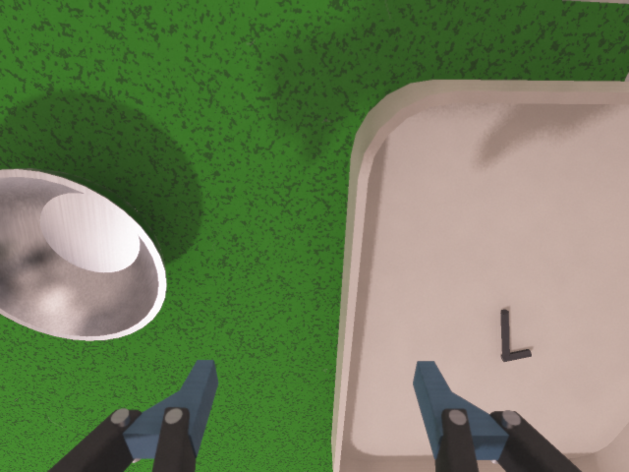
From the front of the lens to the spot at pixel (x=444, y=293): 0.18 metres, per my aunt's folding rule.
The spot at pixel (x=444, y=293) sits 0.18 metres from the camera.
